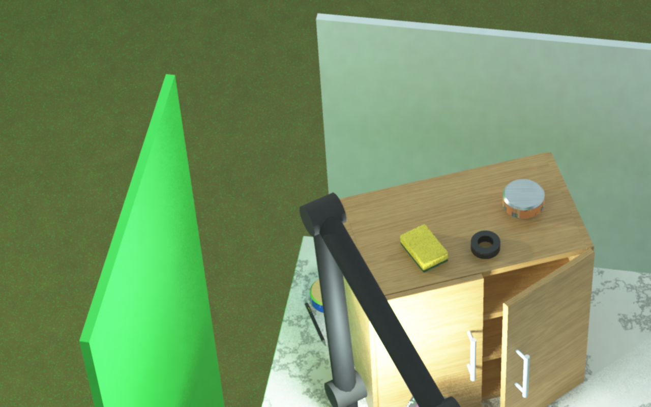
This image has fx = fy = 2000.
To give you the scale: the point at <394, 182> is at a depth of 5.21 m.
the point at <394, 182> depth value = 5.21 m.
